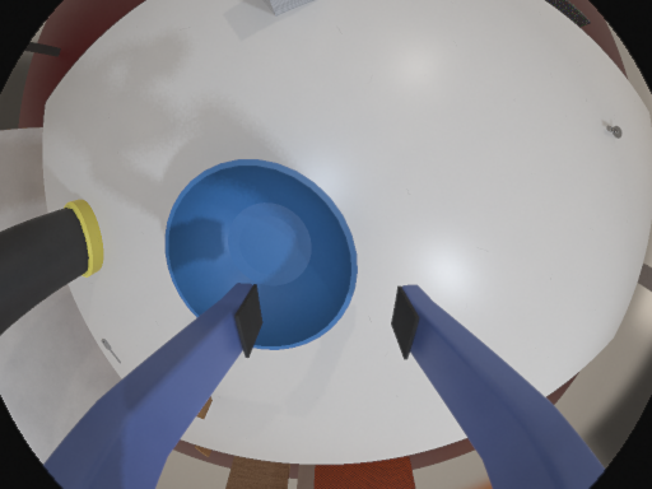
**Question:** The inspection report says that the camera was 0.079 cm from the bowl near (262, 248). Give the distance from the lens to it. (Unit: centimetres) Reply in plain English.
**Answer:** About 14.7 cm, going by the photo. Is 0.079 cm a typo?

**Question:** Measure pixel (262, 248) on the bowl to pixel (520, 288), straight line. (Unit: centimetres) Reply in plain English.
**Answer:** They're about 23.9 cm apart.

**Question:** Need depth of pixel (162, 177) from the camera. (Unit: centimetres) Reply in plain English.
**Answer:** 13.5 cm or so.

